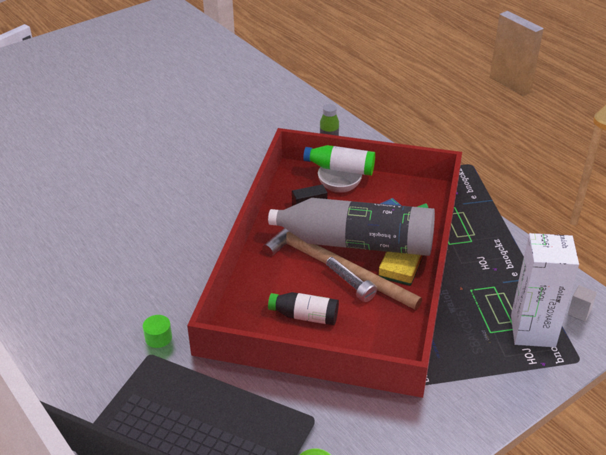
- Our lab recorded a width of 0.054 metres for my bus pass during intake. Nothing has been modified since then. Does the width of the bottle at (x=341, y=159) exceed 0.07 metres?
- No.
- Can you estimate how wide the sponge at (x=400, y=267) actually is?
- 0.07 metres.
